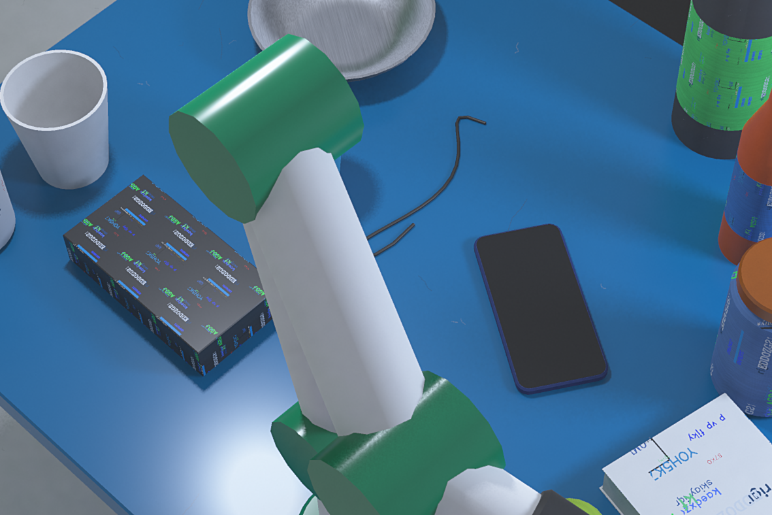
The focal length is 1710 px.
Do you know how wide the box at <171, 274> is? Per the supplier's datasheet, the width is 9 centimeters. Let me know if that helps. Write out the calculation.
True span = 9.0 cm (given)
So the width is 9.0 cm.
